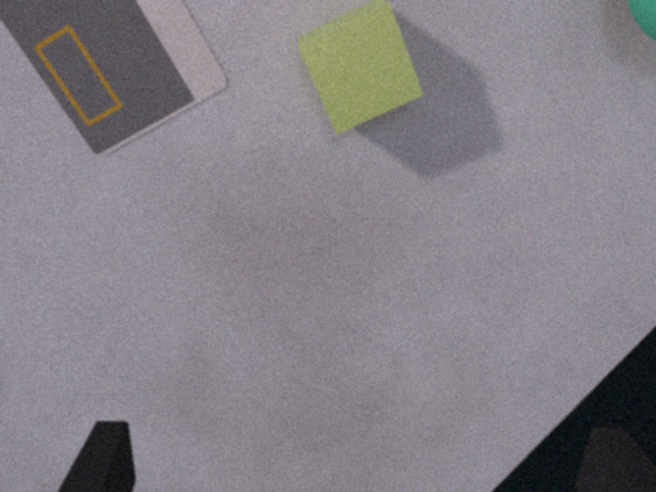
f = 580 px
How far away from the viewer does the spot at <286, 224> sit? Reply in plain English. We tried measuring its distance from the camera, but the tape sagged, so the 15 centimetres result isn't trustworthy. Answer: The depth of the spot at <286, 224> is 21.4 centimetres.
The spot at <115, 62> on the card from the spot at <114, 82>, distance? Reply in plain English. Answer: As the crow flies, the spot at <115, 62> on the card to the spot at <114, 82> is 0.7 centimetres.
